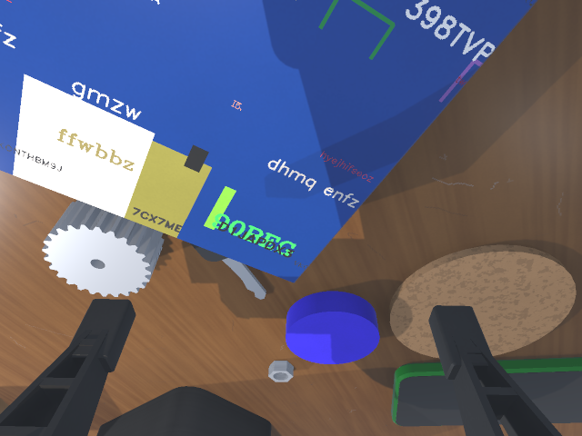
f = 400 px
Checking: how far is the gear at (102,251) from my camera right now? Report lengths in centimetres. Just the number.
15.4

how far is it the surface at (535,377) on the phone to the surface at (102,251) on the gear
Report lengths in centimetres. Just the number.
23.6

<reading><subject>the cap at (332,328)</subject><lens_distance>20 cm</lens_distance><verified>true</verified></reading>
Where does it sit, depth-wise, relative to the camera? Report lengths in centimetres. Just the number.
20

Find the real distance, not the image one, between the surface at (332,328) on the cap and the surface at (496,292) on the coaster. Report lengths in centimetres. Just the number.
8.1

